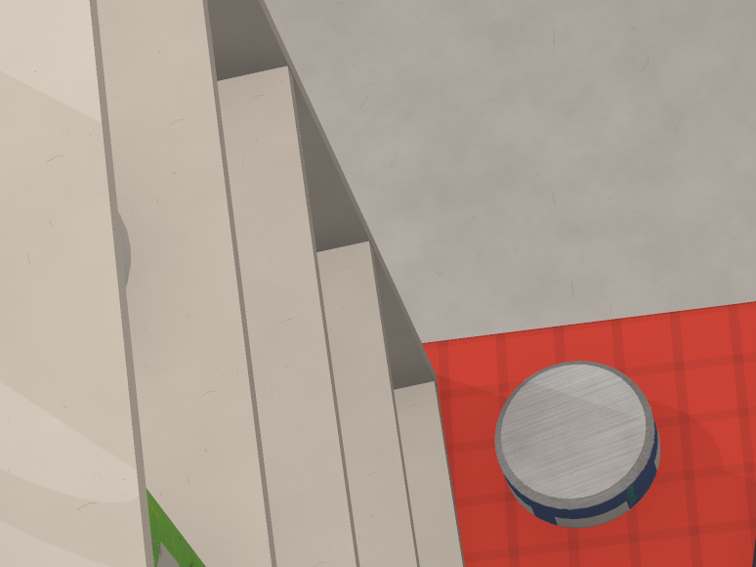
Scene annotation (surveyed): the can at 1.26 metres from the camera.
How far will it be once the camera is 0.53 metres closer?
0.73 metres

